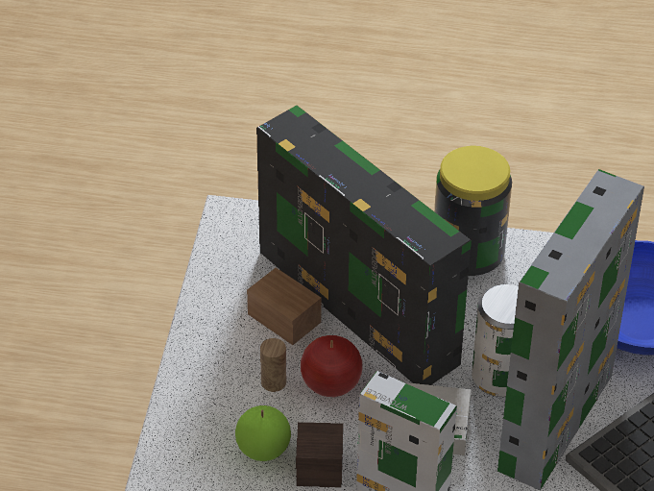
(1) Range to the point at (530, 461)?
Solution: ~203 cm.
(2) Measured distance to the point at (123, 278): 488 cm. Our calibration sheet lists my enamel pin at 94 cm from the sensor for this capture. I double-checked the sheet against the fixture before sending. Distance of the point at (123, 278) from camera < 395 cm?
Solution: No.
